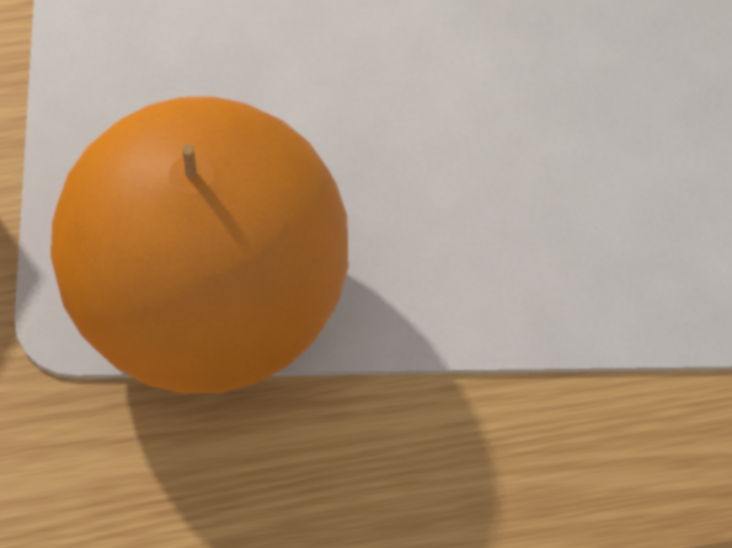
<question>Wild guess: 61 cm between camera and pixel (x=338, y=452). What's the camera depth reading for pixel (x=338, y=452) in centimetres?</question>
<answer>~54.1 centimetres.</answer>
